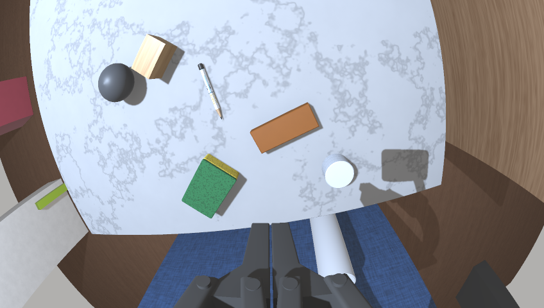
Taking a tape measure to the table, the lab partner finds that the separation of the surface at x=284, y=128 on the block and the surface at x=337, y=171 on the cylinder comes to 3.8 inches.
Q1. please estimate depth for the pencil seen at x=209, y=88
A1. about 11.3 inches

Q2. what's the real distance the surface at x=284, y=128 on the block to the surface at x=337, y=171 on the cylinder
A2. 3.8 inches

